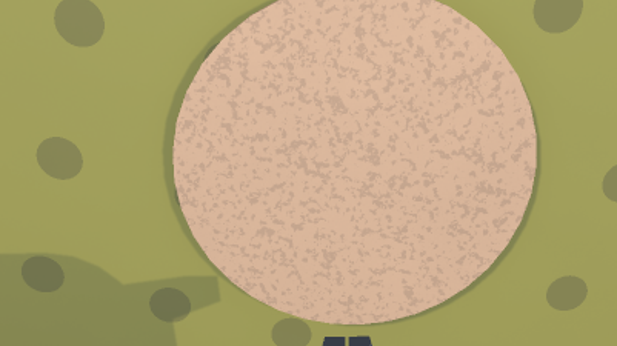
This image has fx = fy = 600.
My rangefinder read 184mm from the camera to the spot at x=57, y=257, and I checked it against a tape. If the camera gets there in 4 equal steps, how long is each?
That would be 46mm.

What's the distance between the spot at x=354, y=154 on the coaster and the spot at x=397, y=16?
38mm

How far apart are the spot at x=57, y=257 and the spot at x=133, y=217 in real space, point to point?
Straight line: 27mm.

